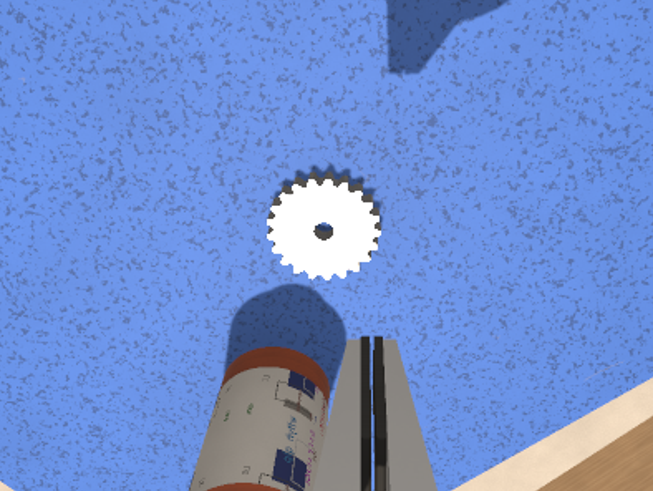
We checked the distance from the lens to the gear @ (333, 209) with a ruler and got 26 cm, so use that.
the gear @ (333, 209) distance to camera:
26 cm
